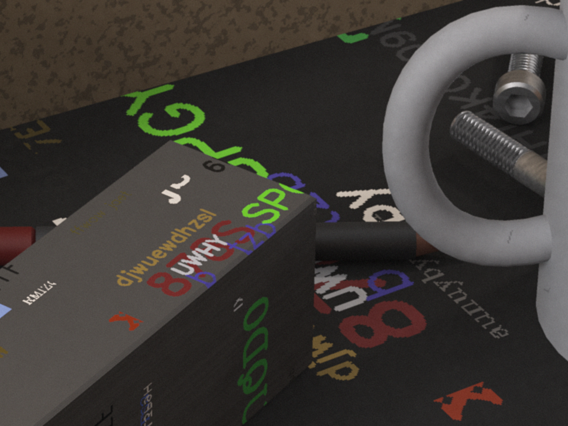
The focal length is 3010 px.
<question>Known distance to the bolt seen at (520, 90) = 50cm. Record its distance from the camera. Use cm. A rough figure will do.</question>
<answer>50cm</answer>
